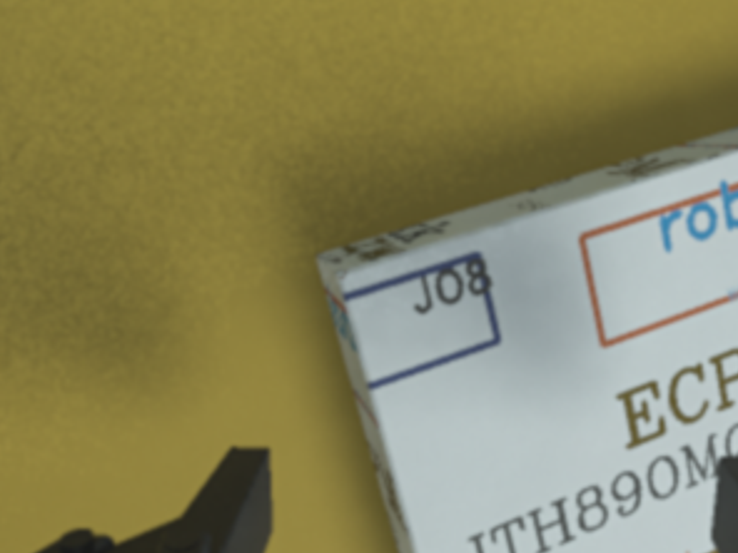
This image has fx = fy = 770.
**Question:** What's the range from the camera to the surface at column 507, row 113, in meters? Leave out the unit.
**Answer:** 0.18

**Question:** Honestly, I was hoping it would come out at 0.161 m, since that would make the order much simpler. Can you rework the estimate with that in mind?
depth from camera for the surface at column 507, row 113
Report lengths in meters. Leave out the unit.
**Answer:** 0.18

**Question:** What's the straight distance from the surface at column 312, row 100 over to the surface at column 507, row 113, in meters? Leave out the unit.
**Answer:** 0.046

